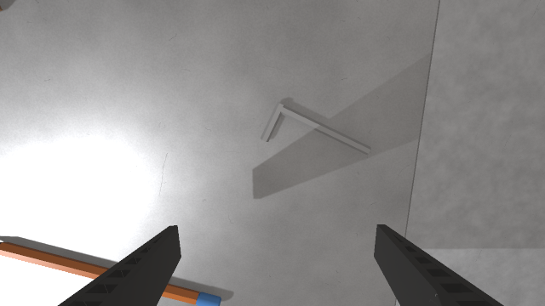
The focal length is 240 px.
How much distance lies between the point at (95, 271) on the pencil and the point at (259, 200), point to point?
10.9 cm.
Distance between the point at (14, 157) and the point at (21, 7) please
7.9 cm.
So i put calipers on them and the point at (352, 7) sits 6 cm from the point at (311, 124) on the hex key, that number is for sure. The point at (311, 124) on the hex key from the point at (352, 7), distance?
6 cm.
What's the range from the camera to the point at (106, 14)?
11.9 cm.
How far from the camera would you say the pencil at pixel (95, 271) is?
14.8 cm.
